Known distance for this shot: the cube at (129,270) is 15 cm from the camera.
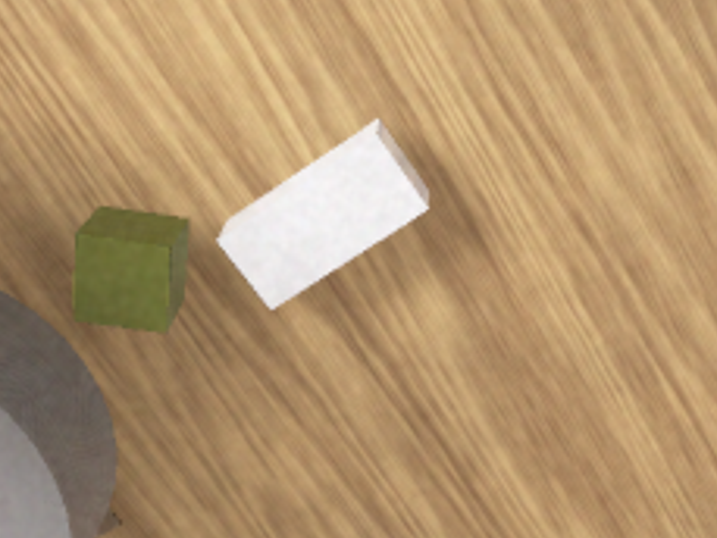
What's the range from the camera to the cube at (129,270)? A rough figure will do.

15 cm

